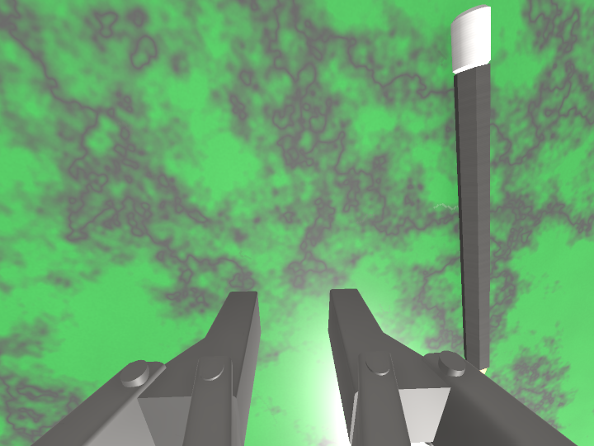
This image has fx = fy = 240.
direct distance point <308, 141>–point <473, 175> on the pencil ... 0.051 m.
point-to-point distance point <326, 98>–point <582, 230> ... 0.116 m.
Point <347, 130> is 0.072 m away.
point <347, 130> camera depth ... 0.072 m.
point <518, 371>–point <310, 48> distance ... 0.164 m.
